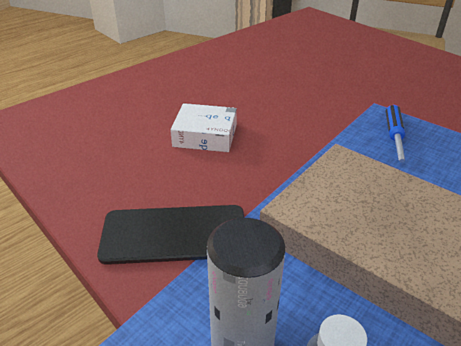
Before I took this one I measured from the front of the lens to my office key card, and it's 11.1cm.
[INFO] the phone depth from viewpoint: 47.3cm.
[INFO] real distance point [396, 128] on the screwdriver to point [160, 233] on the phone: 35.7cm.
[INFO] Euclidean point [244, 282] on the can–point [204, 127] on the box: 34.4cm.
